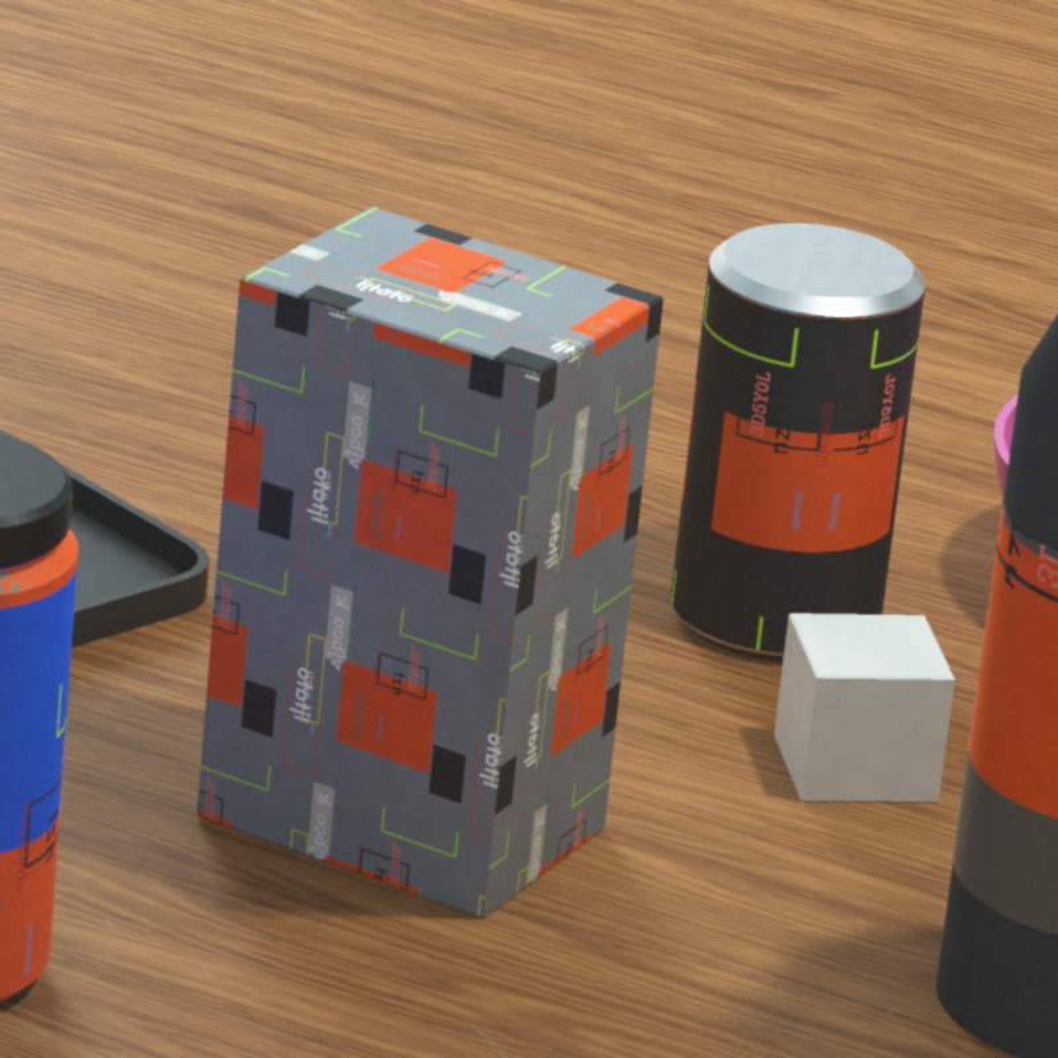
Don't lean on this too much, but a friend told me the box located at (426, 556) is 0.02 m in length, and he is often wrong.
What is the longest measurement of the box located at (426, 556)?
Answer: 0.18 m
